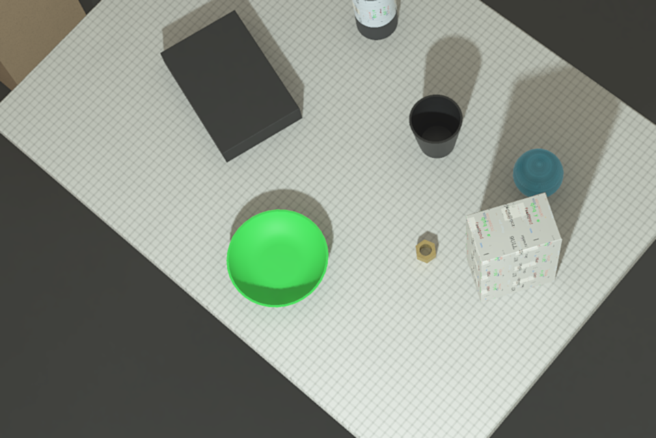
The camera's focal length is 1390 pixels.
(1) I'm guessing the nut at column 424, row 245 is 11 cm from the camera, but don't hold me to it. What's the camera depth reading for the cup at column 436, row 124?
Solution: ~192 cm
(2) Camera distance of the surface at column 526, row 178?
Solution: ~182 cm
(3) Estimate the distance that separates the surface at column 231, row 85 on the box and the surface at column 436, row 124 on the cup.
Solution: ~29 cm
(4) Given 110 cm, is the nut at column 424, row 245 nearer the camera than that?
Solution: nope
